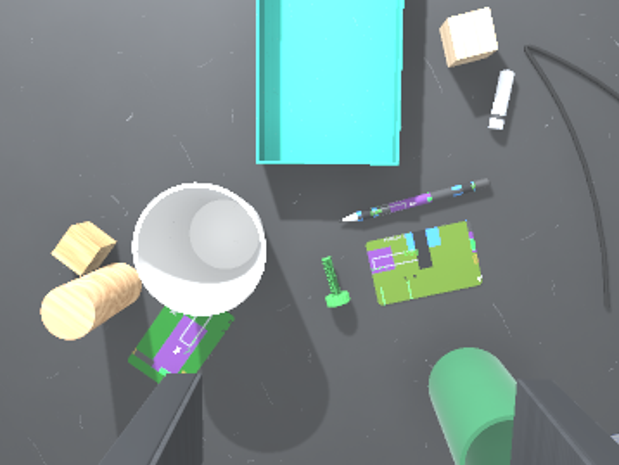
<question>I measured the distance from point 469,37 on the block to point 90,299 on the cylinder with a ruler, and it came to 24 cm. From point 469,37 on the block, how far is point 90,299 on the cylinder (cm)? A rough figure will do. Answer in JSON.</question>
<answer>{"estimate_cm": 24}</answer>
